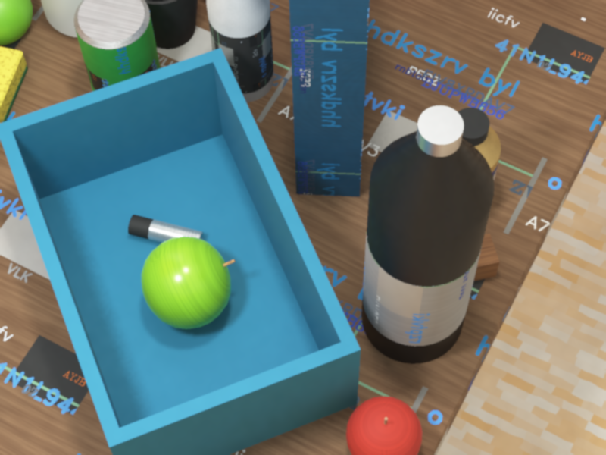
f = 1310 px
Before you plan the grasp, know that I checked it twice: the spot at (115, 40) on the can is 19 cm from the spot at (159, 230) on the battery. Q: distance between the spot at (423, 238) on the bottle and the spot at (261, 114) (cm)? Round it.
41 cm

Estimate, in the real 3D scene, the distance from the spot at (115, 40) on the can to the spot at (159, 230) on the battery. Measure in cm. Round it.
19 cm

